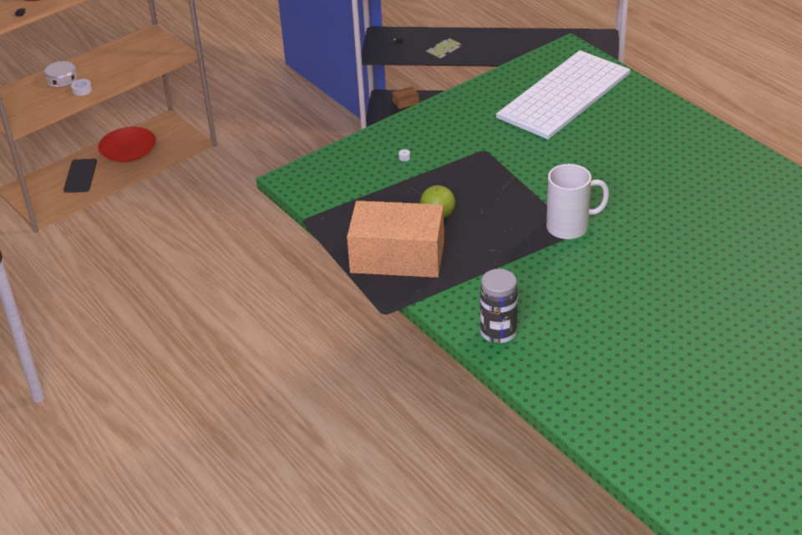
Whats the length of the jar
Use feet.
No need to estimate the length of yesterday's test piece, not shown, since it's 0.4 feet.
0.4 feet.
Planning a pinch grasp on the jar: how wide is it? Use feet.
0.2 feet.
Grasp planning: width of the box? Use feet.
0.6 feet.
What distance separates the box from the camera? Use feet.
7.7 feet.
